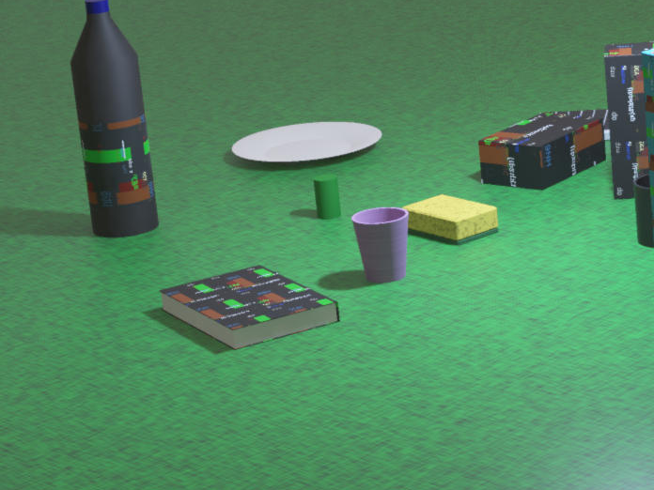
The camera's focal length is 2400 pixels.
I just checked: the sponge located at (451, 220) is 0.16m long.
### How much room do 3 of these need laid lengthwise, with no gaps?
That would be 0.48m.

